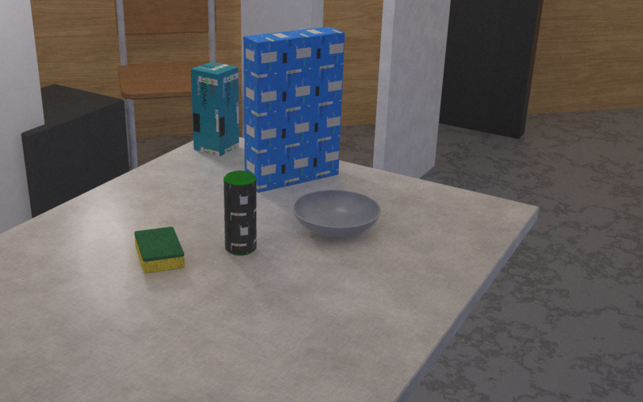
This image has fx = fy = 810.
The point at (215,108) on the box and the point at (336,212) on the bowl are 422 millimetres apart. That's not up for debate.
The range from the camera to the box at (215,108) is 1839 millimetres.
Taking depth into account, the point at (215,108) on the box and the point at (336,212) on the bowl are 422 millimetres apart.
